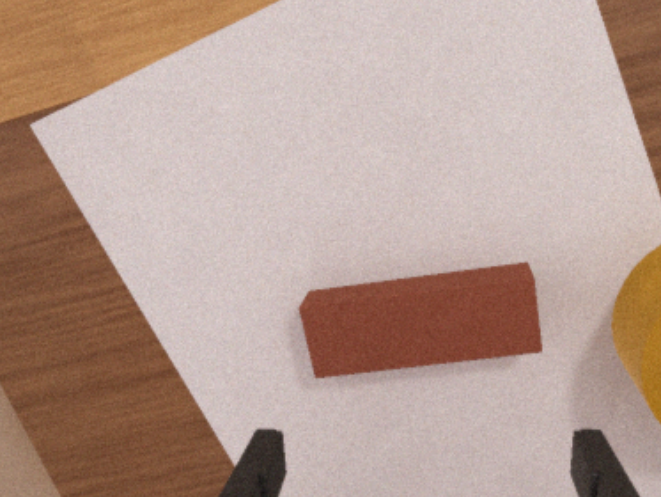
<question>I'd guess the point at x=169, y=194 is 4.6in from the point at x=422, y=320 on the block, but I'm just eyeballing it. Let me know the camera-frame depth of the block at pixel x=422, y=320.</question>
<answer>It's 11.3in away.</answer>
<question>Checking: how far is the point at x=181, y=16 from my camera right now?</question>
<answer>Looks like 36.4in.</answer>
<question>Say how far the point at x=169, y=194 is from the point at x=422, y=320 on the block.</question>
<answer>Roughly 6.2in in a straight line.</answer>
